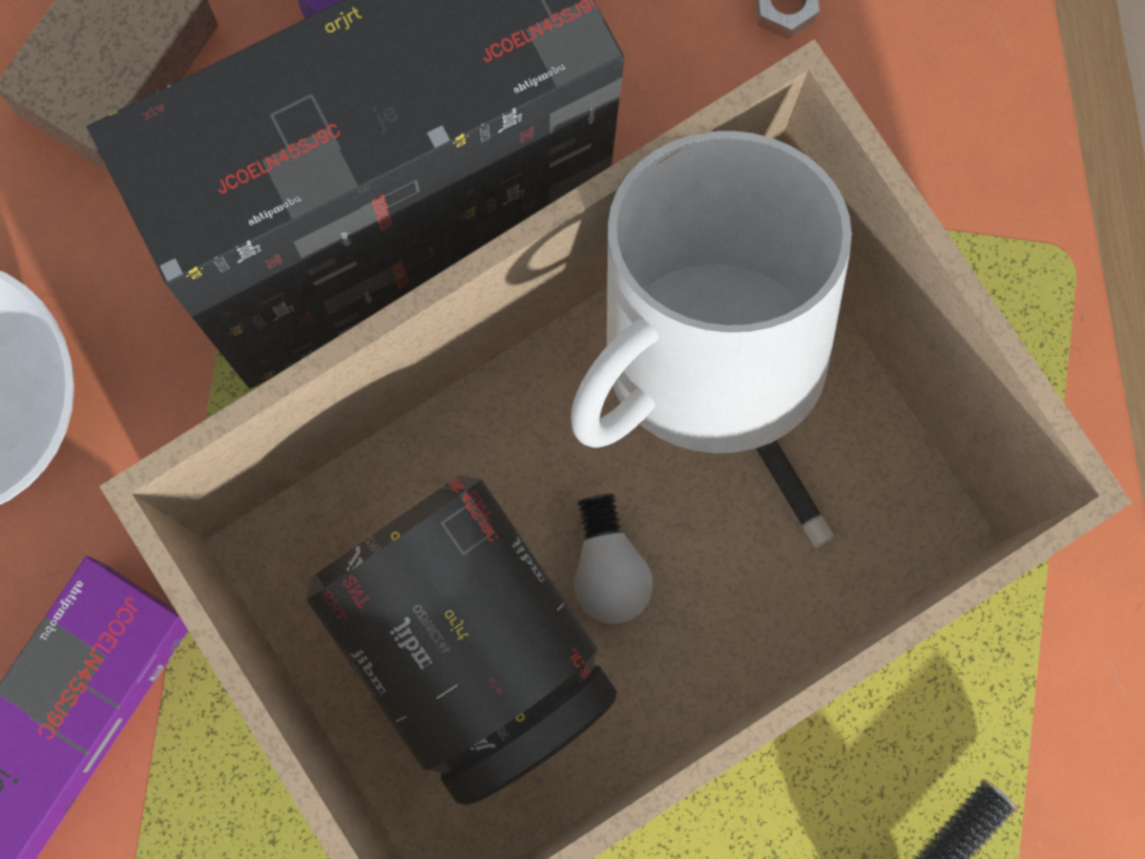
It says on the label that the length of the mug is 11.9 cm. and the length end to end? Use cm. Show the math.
Real size ≈ 11.9 cm (as stated)
So the length is 11.9 cm.
